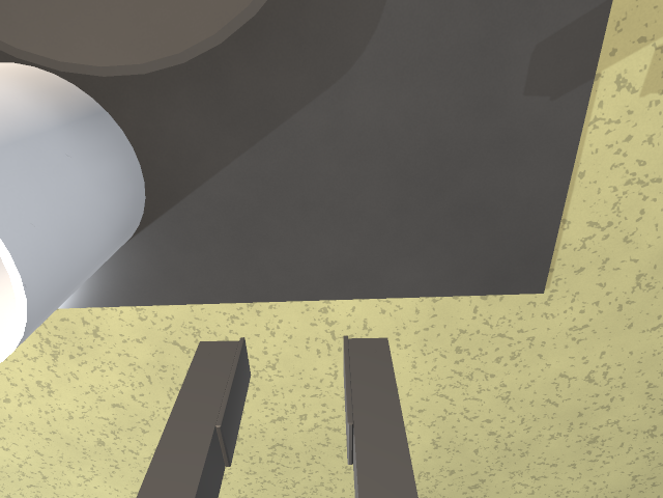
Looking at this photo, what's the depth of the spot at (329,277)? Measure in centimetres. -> 19.5cm.
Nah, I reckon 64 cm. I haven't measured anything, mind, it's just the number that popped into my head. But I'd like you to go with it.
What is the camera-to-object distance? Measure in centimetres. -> 19.5cm.
